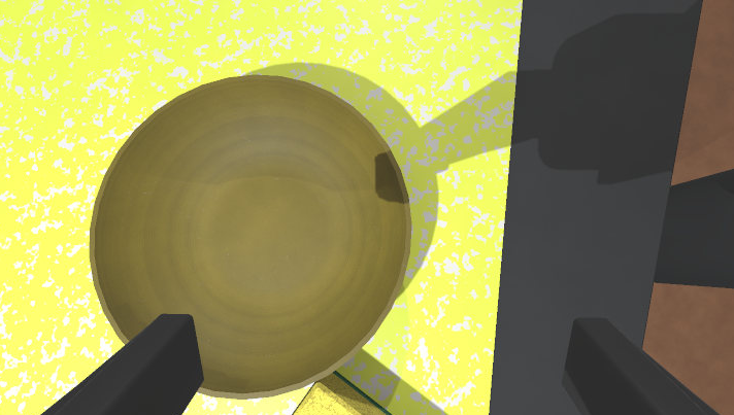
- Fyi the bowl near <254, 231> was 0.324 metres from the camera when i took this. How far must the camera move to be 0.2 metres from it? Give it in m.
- 0.124 metres
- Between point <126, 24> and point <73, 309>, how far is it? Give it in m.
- Around 0.283 metres
